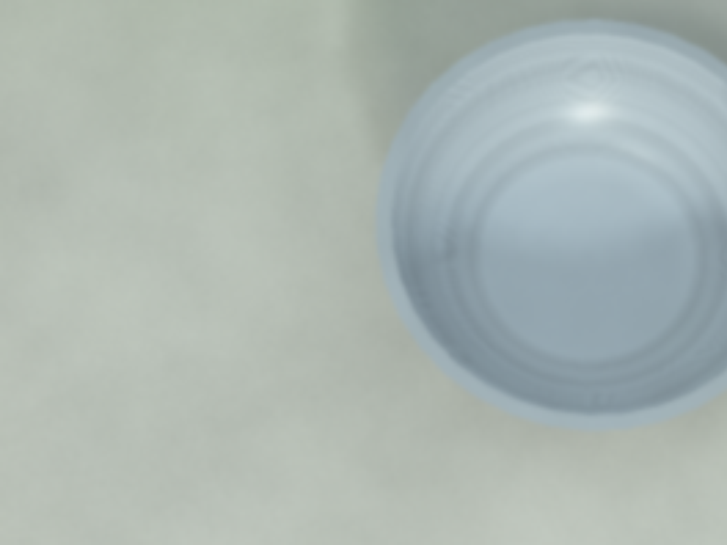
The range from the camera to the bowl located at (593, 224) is 59.6cm.
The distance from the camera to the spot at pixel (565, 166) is 60cm.
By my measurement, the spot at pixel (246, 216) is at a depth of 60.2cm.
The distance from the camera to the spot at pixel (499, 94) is 59.2cm.
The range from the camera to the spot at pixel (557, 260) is 59.4cm.
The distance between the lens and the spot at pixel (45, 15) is 61.6cm.
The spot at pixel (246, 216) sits 60.2cm from the camera.
